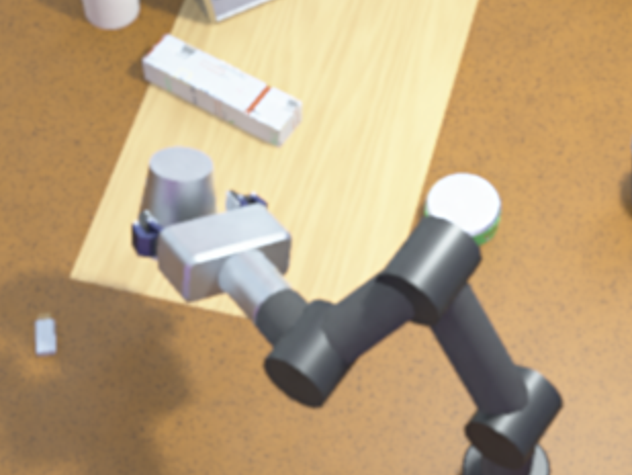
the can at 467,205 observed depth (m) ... 2.1
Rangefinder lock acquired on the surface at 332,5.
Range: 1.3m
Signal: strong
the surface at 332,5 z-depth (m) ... 1.3
